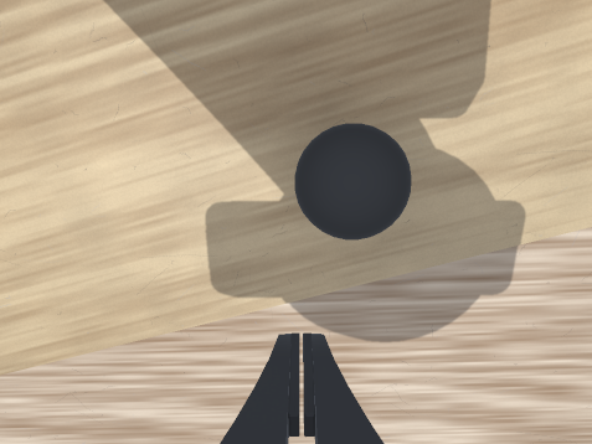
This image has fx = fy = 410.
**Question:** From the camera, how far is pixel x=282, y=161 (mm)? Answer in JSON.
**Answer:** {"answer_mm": 160}

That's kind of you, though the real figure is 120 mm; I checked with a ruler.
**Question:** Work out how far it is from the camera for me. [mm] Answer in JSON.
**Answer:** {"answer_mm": 120}

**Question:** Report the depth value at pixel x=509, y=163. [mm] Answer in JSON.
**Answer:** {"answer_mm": 119}

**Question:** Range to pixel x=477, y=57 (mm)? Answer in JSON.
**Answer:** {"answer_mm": 110}

